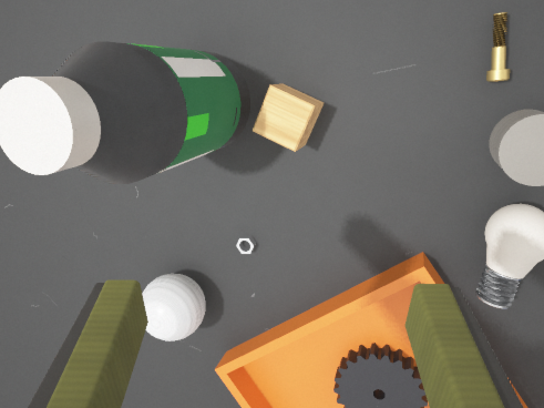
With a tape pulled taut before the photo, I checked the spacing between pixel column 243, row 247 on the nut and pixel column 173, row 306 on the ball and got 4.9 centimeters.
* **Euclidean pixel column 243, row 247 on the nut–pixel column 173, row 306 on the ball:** 4.9 centimeters
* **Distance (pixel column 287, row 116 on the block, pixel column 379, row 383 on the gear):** 14.7 centimeters
